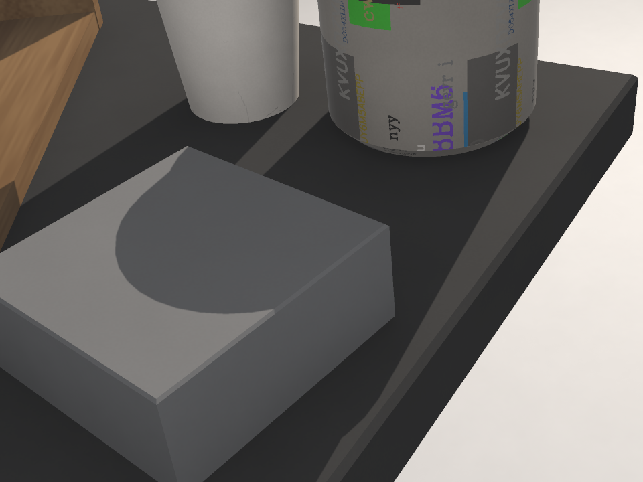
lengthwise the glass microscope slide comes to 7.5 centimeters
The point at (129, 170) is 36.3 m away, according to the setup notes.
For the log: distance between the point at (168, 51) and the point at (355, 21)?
approximately 15.7 centimeters
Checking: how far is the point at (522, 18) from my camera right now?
approximately 32.7 centimeters
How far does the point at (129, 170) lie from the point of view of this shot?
36.3 m can't be right. It looks like about 36.3 centimeters.
